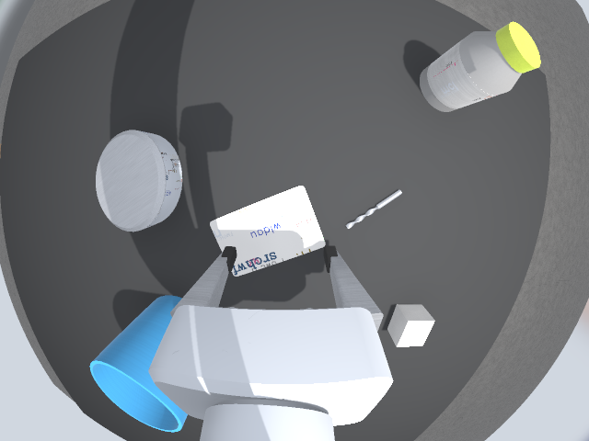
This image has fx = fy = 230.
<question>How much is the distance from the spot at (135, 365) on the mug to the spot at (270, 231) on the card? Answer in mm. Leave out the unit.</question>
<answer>150</answer>
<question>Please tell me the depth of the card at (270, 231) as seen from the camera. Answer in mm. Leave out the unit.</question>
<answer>186</answer>
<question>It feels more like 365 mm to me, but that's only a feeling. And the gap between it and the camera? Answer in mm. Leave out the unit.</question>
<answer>186</answer>
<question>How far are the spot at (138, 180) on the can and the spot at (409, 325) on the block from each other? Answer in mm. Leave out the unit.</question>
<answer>254</answer>
